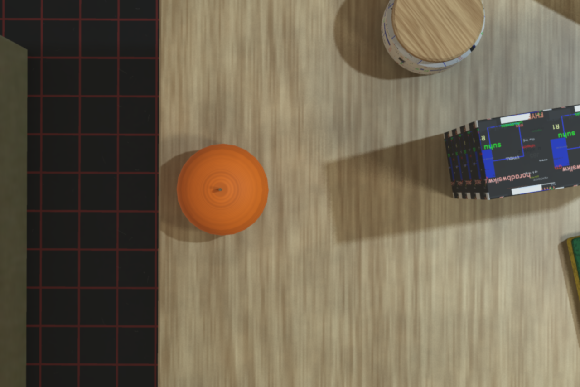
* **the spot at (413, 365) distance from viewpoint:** 1.3 m
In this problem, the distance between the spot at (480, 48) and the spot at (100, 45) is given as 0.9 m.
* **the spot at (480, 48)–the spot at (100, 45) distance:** 0.9 m
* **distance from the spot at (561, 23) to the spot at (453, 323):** 0.3 m
